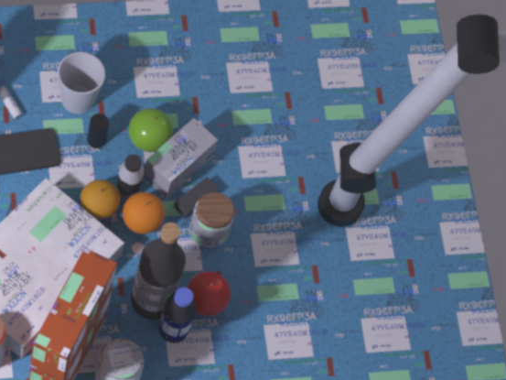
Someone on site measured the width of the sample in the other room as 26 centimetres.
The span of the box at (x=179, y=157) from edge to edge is 8 centimetres.
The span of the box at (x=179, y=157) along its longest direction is 14 centimetres.
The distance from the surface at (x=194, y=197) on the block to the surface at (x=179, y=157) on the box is 8 centimetres.
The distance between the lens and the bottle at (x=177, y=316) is 301 centimetres.
